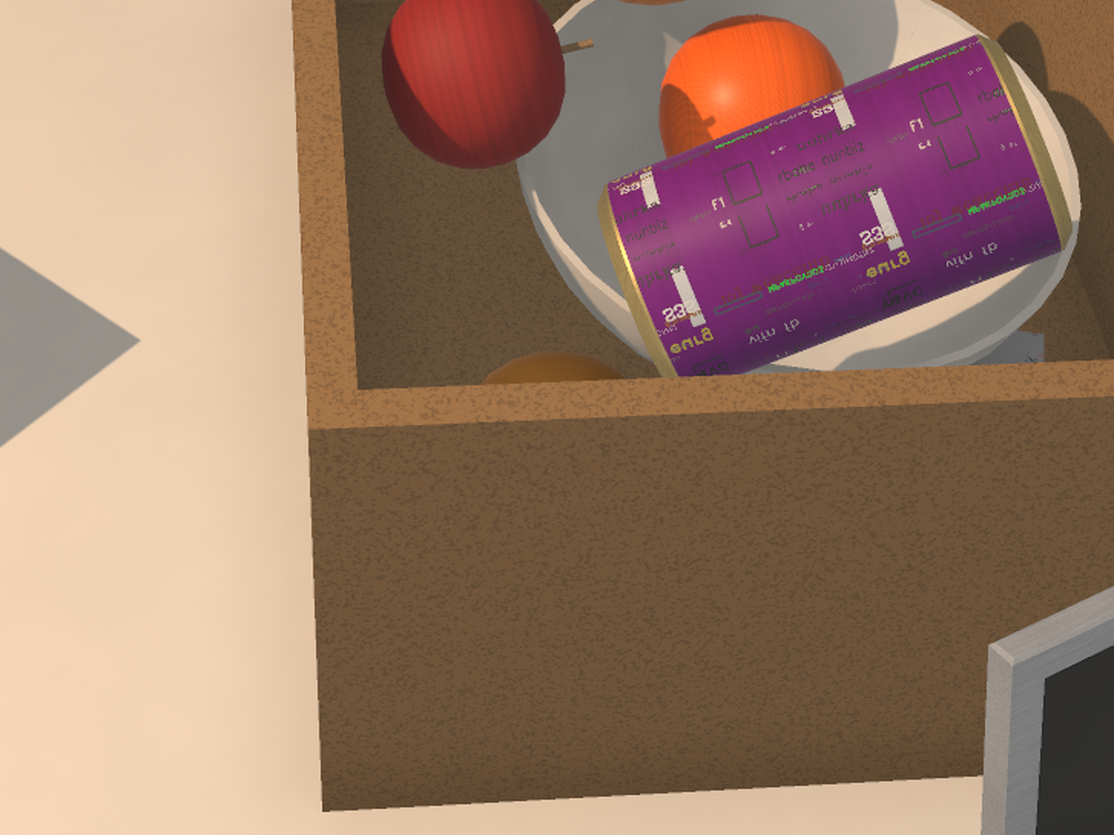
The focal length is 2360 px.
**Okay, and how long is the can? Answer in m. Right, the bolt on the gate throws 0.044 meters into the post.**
It measures roughly 0.121 meters.

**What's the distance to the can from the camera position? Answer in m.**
Depth: 0.647 meters.

